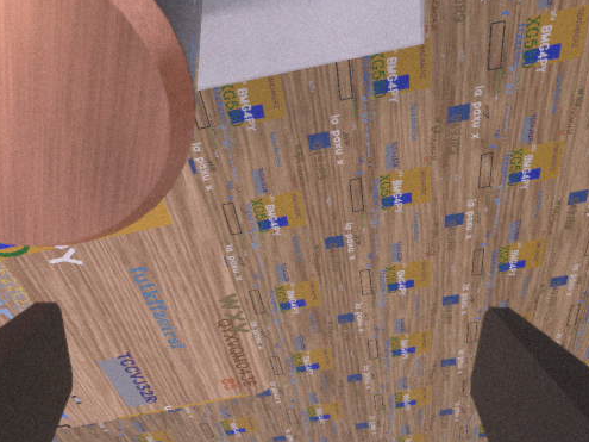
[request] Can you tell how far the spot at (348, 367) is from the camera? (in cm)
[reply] 142.5cm
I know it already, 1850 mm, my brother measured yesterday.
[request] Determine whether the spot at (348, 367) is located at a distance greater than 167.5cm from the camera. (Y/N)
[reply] Y
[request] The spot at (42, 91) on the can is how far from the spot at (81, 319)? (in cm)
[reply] 30.7cm
